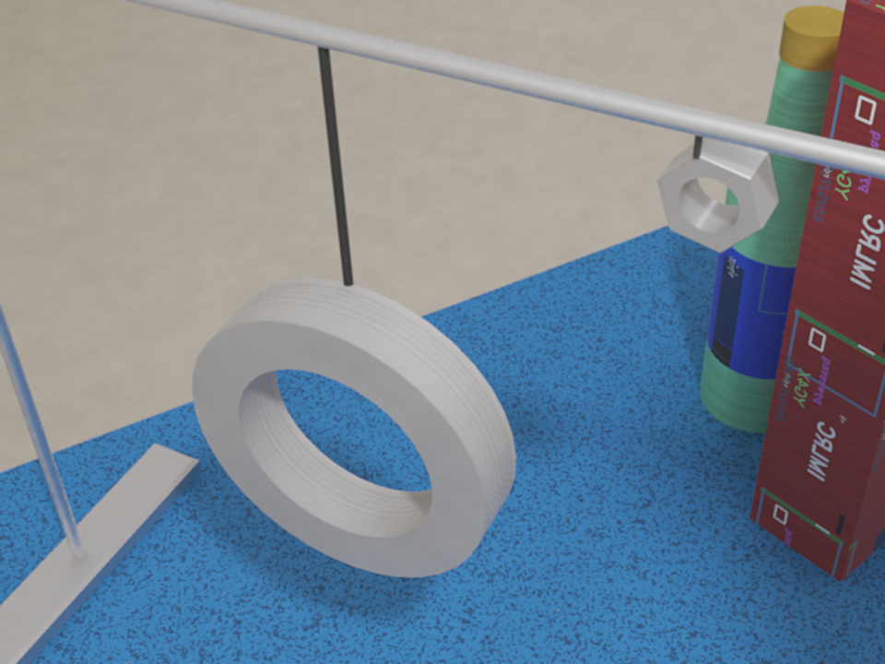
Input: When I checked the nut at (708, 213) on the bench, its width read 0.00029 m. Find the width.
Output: 0.00029 m can't be right. It looks like about 0.028 m.
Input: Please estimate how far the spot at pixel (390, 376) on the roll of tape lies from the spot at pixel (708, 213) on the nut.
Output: 0.113 m.
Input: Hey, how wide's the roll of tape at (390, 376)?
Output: 0.11 m.
